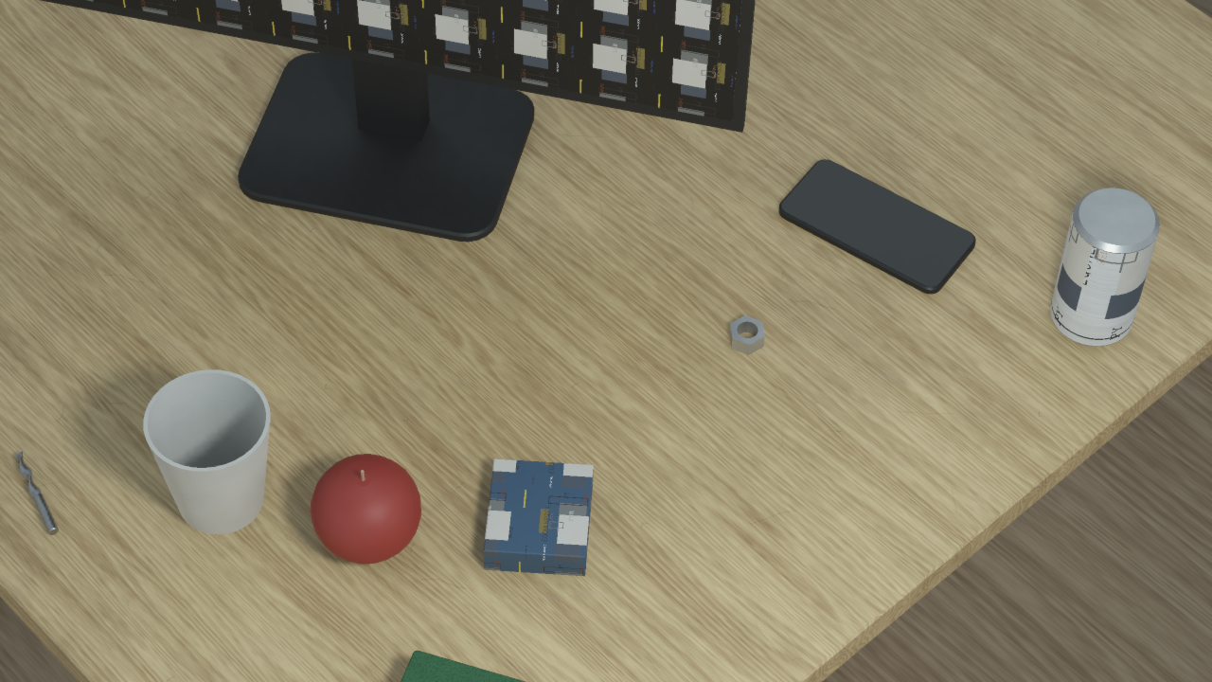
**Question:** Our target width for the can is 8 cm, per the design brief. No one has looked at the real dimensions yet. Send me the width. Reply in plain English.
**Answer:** Approximately 6 cm.

